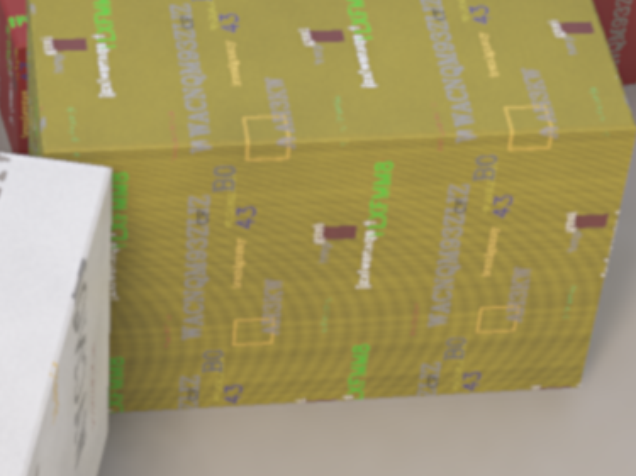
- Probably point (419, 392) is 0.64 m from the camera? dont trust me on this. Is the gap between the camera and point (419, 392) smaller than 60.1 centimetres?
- Yes.
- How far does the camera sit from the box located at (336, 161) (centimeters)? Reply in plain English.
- About 45.6 centimetres from the camera.
